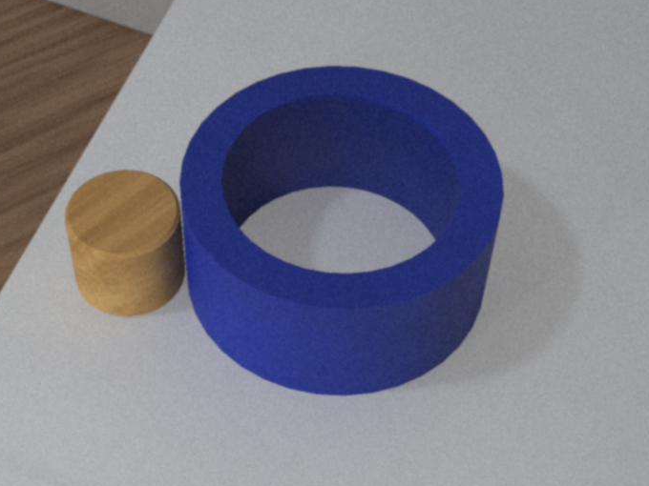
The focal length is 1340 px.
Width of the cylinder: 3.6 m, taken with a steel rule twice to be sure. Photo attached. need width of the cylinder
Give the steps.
3.6 m can't be right, so I'll go by the picture.
Depth ≈ 43.6 cm
Edge pixels: (71, 249), (182, 236)
Size in pixels = √((182 - 71)² + (249 - 236)²) = 112 px
Actual size = depth · size in pixels / focal length = 43.6 · 112 / 1340 = 3.6 cm
